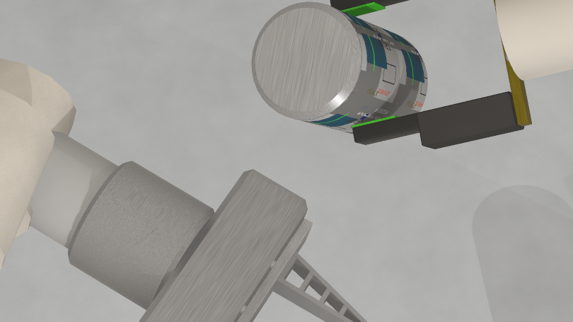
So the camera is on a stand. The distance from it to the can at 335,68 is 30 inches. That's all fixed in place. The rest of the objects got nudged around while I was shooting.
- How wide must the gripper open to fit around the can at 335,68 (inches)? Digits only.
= 2
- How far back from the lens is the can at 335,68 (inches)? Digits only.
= 30
